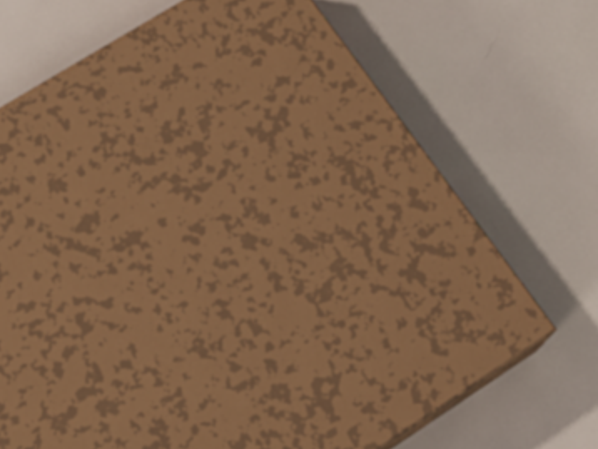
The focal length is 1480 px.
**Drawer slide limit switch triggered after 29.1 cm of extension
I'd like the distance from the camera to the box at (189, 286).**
Roughly 46.9 cm from the viewpoint.

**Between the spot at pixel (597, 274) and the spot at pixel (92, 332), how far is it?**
Straight line: 17.5 cm.

